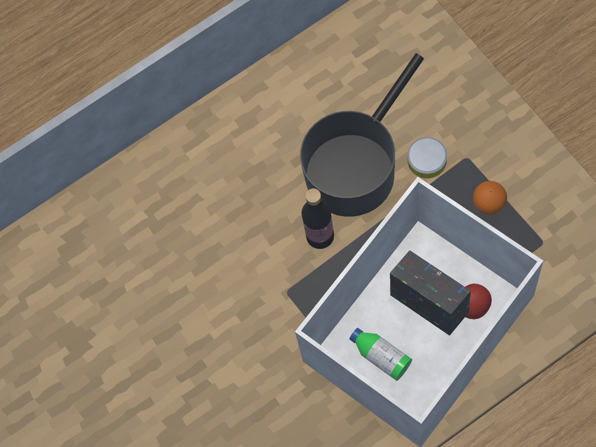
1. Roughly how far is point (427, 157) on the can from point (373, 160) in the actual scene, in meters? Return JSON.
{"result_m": 0.12}
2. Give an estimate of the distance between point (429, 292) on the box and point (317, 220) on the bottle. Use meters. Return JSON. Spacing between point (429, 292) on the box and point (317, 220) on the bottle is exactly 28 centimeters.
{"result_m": 0.28}
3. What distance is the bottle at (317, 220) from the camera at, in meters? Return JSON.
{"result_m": 2.83}
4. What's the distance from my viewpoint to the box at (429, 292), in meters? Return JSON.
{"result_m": 2.73}
